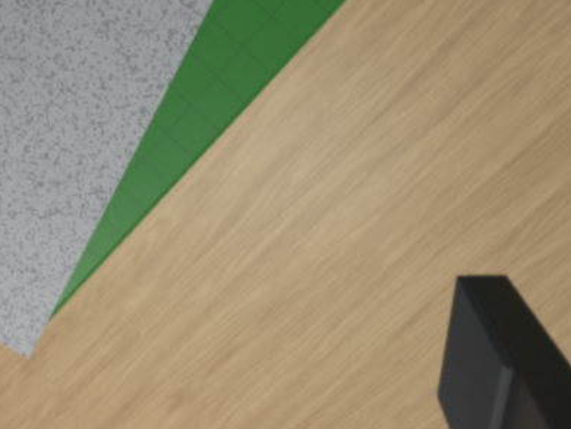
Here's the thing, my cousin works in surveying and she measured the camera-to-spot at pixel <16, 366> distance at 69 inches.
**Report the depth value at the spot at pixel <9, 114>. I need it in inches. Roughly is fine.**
About 15 inches.

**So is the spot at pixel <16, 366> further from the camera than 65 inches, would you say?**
Yes.

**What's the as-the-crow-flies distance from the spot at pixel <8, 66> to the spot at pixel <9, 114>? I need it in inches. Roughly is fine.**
About 1 inch.

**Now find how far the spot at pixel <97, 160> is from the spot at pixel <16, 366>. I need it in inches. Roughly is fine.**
About 60 inches.

